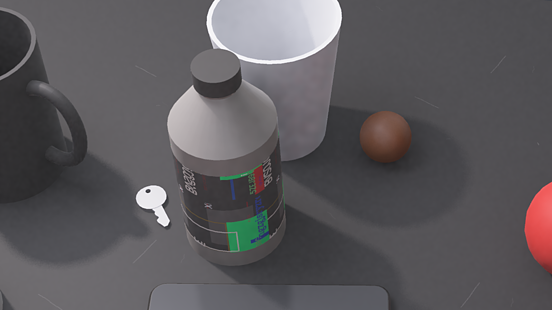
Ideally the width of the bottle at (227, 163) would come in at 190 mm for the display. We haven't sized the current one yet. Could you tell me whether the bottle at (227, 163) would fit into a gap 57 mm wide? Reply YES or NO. NO
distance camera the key 833 mm
